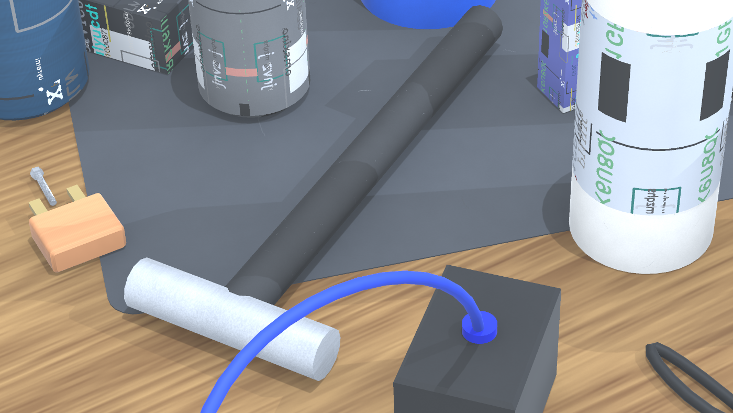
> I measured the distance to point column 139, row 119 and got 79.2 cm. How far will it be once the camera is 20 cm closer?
59.2 cm
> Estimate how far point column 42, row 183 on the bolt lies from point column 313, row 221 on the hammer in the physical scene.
approx. 12.8 cm
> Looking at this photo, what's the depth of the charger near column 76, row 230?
approx. 71.8 cm
